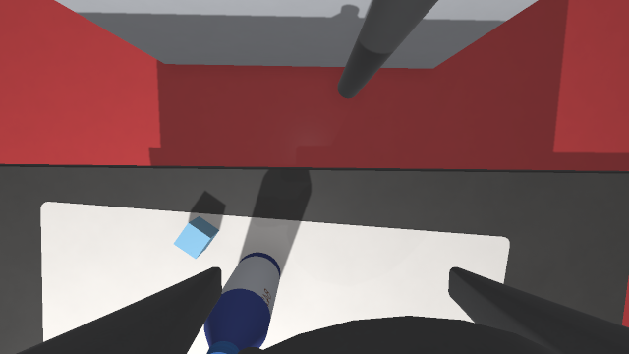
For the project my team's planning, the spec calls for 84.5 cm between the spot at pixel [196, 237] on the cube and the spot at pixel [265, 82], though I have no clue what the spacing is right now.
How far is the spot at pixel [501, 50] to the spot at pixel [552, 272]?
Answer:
103.6 cm
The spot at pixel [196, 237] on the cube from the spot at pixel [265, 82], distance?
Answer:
88.1 cm
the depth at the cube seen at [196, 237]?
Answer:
36.2 cm
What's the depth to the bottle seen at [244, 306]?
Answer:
27.5 cm
